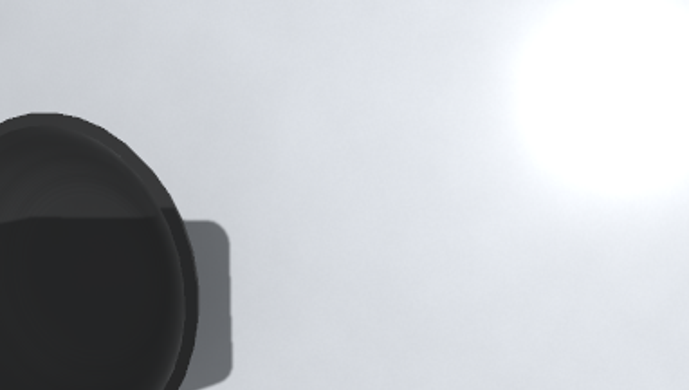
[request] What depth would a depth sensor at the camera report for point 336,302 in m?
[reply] About 0.155 m
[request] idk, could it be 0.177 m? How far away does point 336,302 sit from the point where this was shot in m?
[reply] About 0.155 m
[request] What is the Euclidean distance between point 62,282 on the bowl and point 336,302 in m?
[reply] About 0.075 m
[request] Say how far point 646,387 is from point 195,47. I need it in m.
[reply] About 0.145 m
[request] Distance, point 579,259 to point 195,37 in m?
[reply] About 0.111 m
